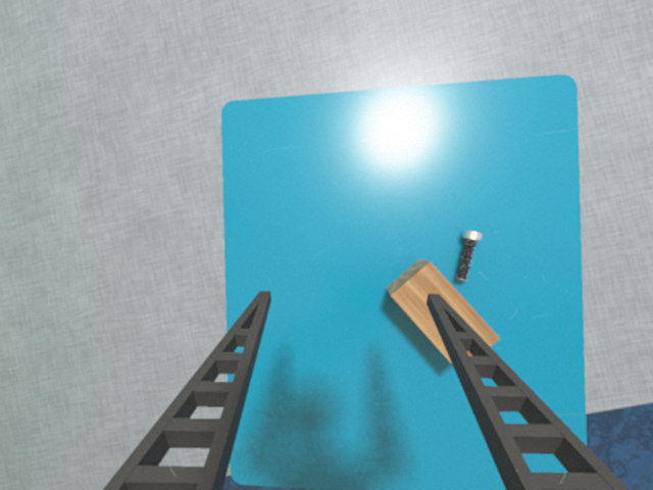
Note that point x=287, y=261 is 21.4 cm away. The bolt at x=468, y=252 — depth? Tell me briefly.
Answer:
Along the camera's viewing axis, the bolt at x=468, y=252 is 19.3 cm out.
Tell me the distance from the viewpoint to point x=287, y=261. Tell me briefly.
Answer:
The distance from the camera to point x=287, y=261 is 21.4 cm.
